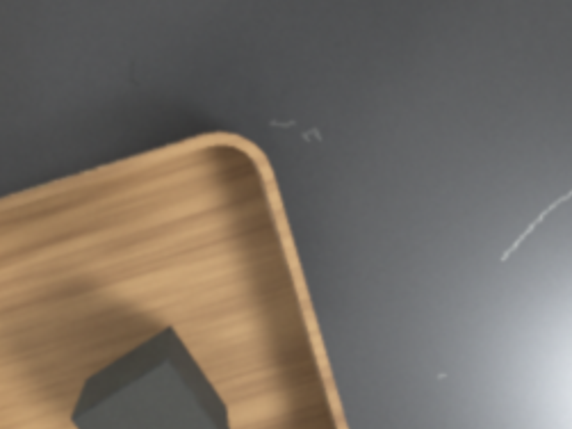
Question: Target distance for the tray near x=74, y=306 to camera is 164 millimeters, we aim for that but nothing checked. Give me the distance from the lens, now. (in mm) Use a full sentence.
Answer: Along the camera's viewing axis, the tray near x=74, y=306 is 200 mm out.

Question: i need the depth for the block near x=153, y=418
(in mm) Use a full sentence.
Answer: Relative to the camera, the block near x=153, y=418 sits at a depth of 177 mm.

